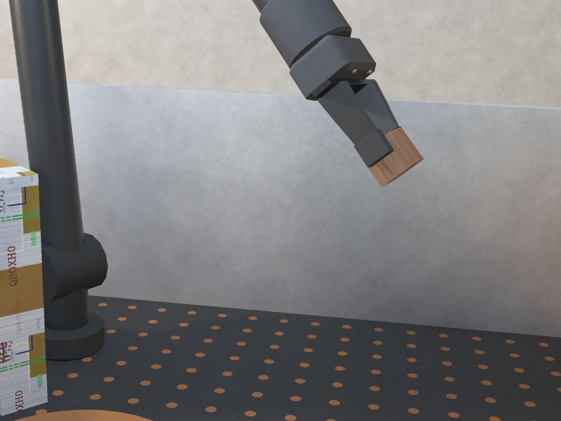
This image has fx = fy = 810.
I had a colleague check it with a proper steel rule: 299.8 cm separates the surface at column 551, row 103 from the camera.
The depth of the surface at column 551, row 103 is 299.8 cm.
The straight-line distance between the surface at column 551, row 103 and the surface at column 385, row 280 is 205.5 cm.
